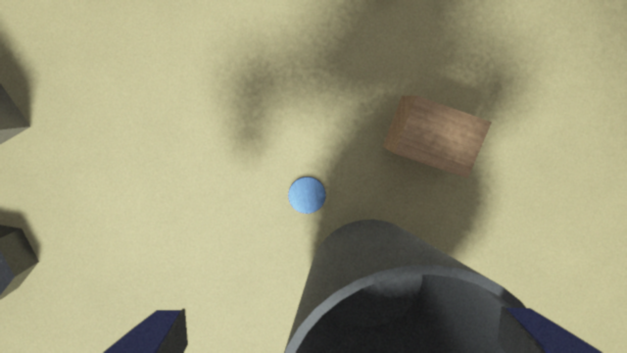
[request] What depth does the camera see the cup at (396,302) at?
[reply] approximately 19.7 centimeters
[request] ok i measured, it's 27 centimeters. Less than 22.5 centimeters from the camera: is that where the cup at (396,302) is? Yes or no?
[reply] no
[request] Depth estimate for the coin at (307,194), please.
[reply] approximately 25.4 centimeters
